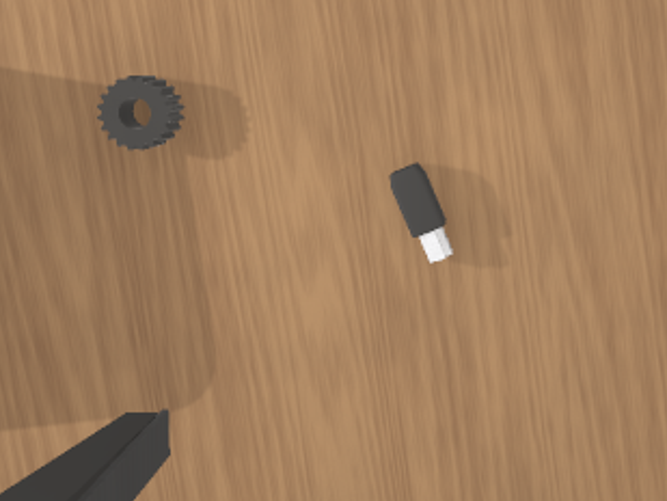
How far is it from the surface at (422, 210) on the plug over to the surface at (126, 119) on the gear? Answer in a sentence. The vector from the surface at (422, 210) on the plug to the surface at (126, 119) on the gear has a length of 15 cm.
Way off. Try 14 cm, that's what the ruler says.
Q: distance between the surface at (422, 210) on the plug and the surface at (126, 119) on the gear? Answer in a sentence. Measured in 3D, the distance from the surface at (422, 210) on the plug to the surface at (126, 119) on the gear is 14 cm.
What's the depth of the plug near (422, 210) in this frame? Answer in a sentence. The z-distance from the camera to the plug near (422, 210) is 32 cm.
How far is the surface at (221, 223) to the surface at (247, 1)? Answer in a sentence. The vector from the surface at (221, 223) to the surface at (247, 1) has a length of 10 cm.
